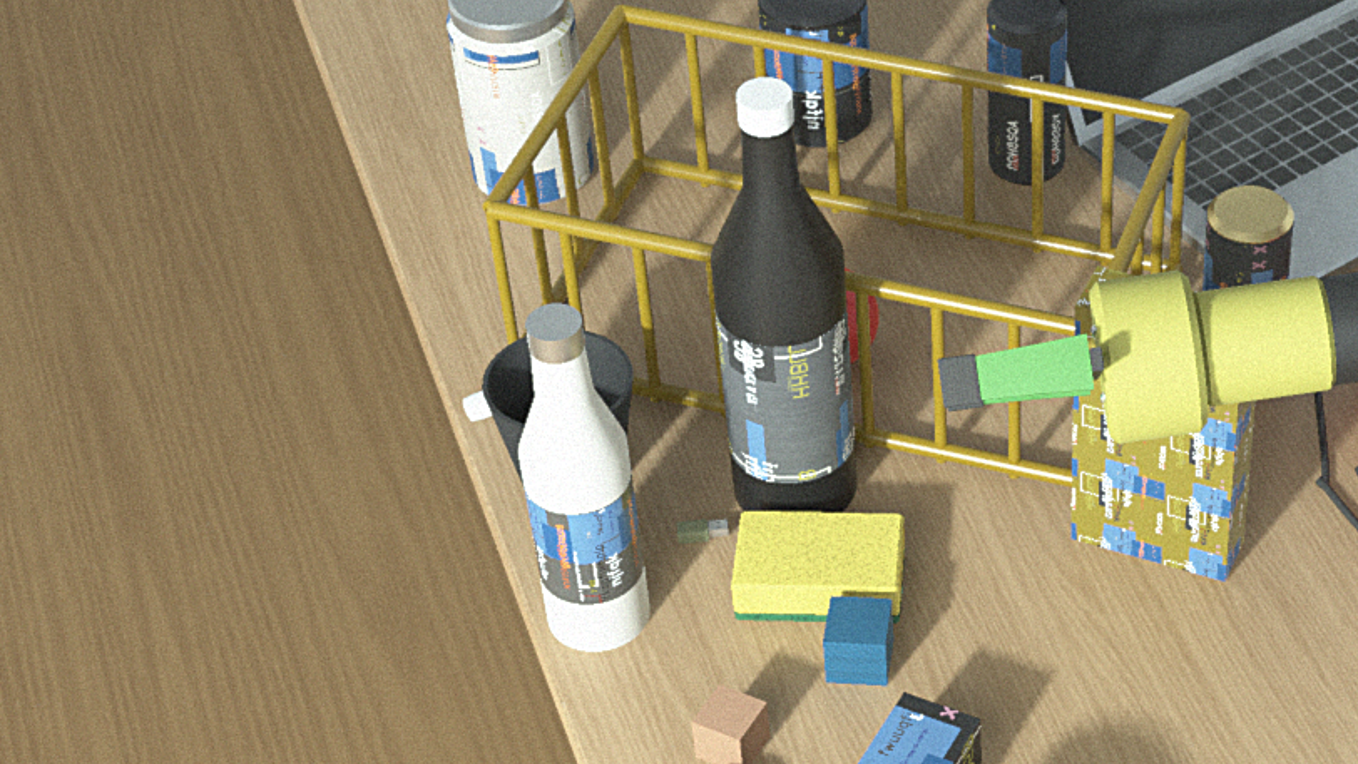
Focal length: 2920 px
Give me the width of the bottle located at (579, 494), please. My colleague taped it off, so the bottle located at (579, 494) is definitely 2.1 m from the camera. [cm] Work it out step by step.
Depth ~ 210.0 cm (given)
Edges: (524, 484), (629, 469)
Apparent span = sqrt((629 - 524)**2 + (484 - 469)**2) = 106 px
True span = depth * apparent span / focal length = 210.0 * 106 / 2920 = 7.6 cm
